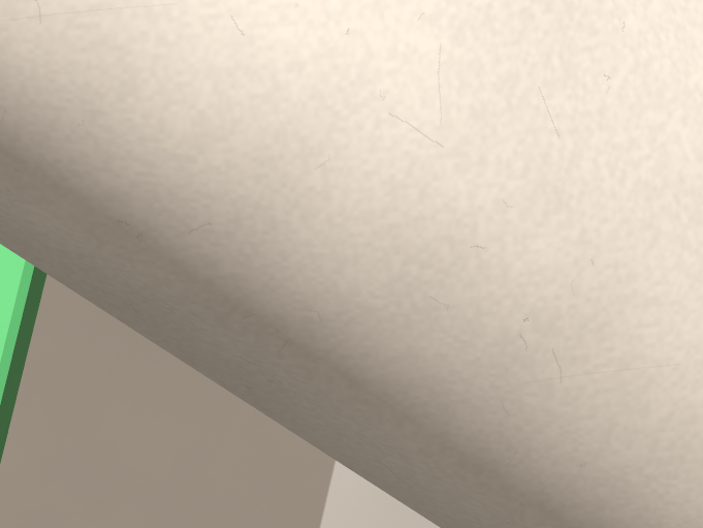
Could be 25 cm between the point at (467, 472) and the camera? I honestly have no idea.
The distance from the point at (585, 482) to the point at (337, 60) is 5 cm.
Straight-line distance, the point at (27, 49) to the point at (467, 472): 6 cm.
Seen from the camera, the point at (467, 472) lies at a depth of 27.6 cm.
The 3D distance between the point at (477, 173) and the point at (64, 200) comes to 3.3 cm.
